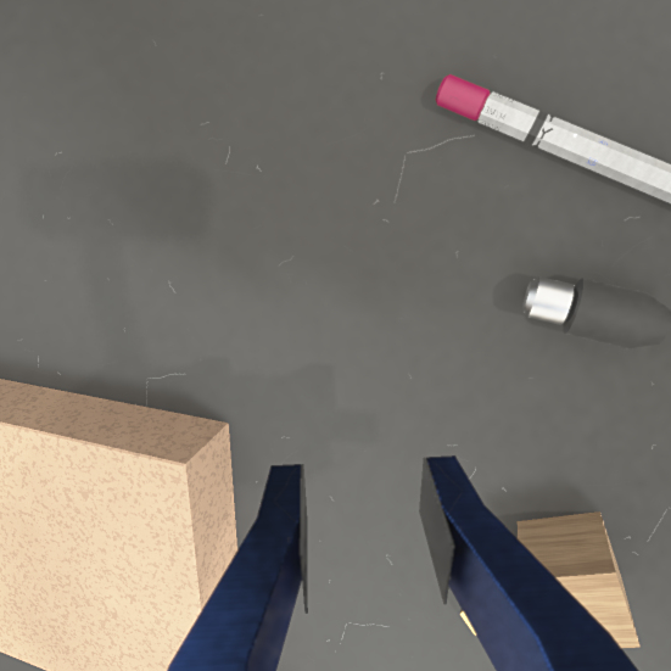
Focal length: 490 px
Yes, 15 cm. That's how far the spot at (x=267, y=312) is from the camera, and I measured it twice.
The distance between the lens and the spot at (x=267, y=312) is 15 cm.
